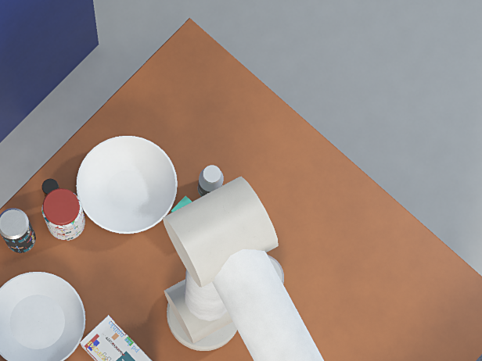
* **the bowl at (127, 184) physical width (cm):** 17
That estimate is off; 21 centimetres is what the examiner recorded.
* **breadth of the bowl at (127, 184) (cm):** 21
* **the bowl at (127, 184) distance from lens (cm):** 266
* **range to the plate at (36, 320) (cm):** 261
